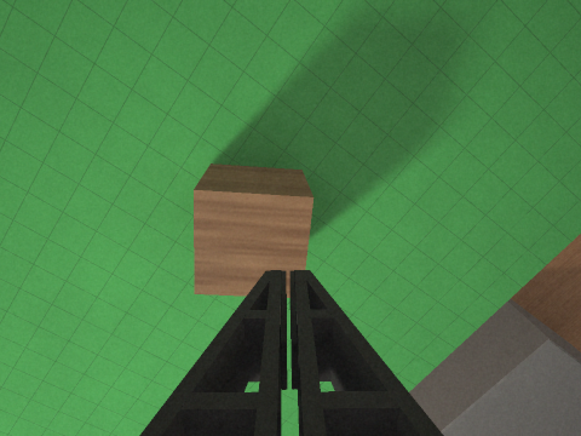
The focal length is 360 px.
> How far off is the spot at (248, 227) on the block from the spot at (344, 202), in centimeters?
The distance is about 7.2cm.
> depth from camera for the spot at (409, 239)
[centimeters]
I'd say 21.6cm.
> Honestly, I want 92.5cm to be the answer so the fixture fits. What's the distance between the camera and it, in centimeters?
Close to 21.6cm.
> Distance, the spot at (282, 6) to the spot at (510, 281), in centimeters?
Approximately 21.1cm.
